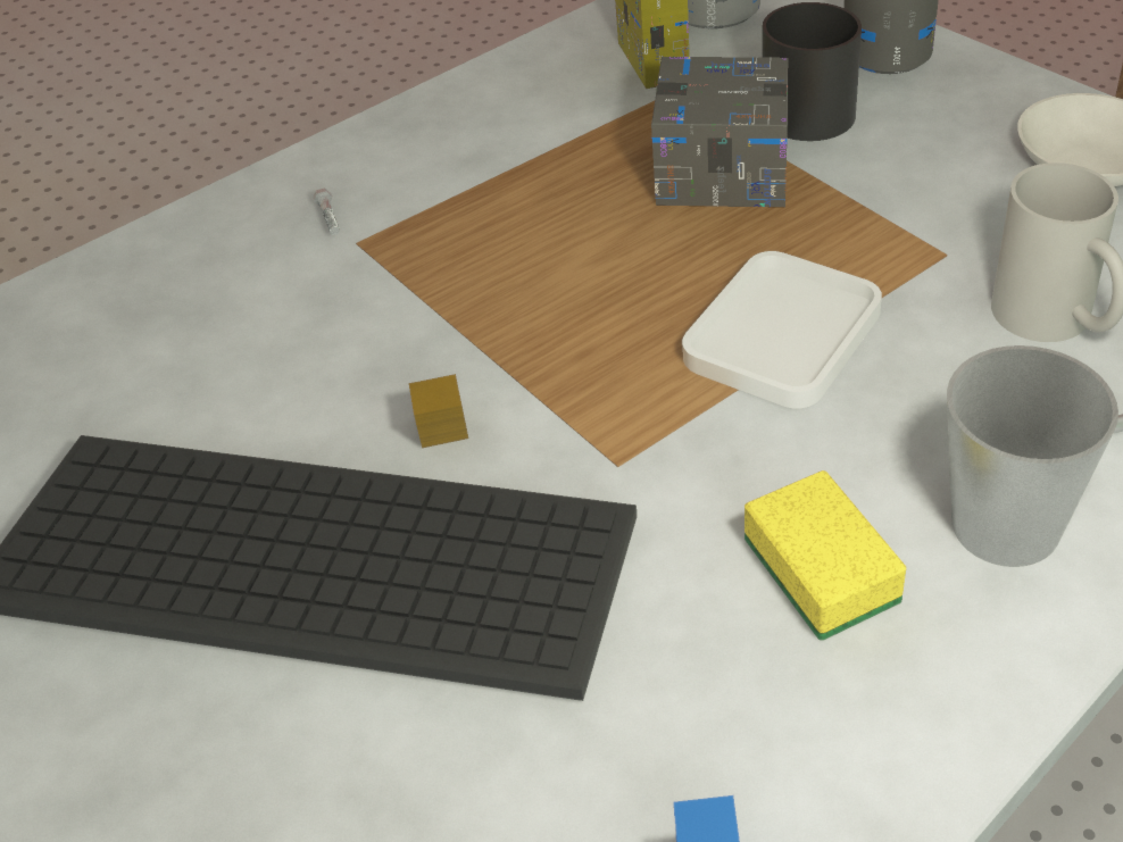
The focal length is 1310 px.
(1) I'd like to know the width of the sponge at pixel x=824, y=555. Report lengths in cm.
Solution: About 6.2 centimetres
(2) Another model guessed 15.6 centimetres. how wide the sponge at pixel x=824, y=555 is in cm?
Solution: About 6.2 centimetres
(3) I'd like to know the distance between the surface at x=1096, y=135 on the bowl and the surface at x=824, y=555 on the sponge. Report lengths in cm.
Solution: About 51.9 centimetres
